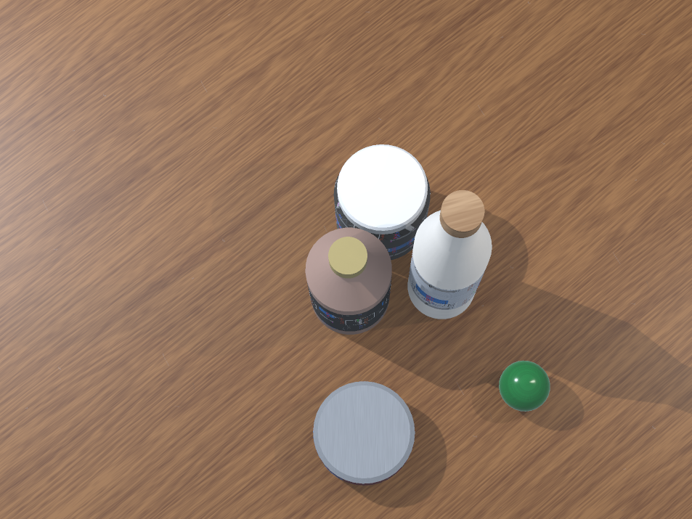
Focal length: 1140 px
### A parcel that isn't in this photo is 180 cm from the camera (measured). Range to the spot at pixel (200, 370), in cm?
The camera is 99.5 cm from the spot at pixel (200, 370).

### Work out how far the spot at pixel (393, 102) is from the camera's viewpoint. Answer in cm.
Looks like 105.4 cm.

